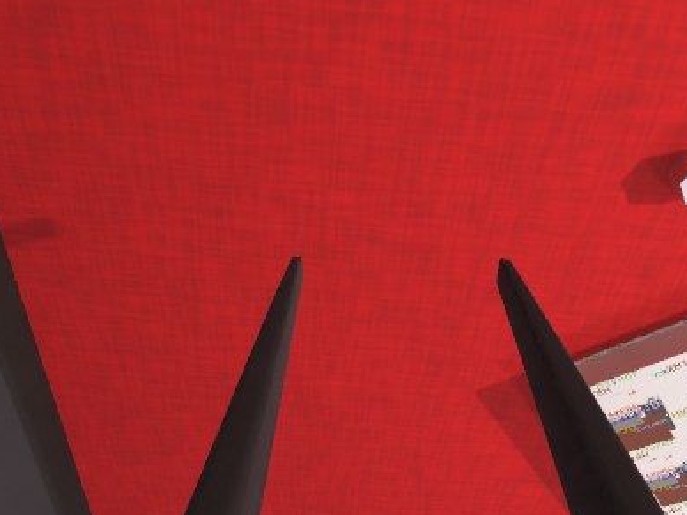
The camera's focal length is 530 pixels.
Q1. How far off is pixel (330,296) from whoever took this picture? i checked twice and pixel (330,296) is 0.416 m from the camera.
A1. 0.416 m

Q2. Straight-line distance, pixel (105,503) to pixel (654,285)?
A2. 0.583 m

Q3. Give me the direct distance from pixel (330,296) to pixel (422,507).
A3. 0.289 m

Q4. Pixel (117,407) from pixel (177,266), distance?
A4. 0.185 m

